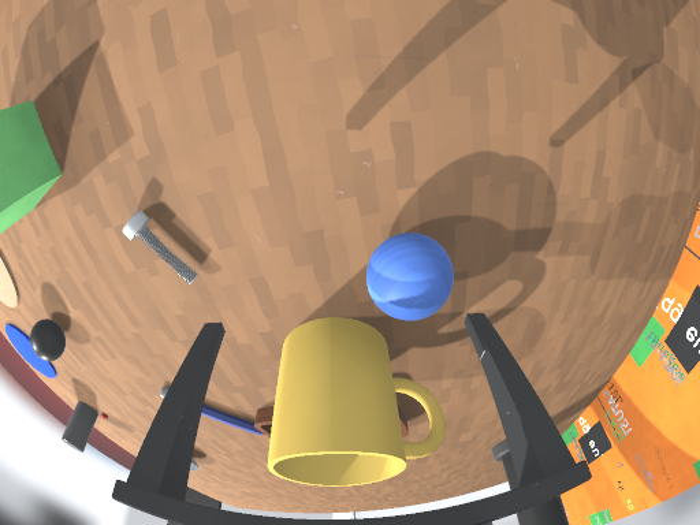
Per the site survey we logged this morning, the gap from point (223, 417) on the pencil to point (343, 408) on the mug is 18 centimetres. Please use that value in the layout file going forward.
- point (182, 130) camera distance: 11 centimetres
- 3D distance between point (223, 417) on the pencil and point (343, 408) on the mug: 18 centimetres
